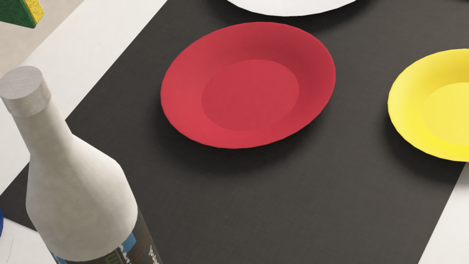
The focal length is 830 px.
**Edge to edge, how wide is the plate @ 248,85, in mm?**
190

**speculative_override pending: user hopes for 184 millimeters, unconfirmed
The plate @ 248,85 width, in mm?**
190

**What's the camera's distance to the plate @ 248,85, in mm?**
916

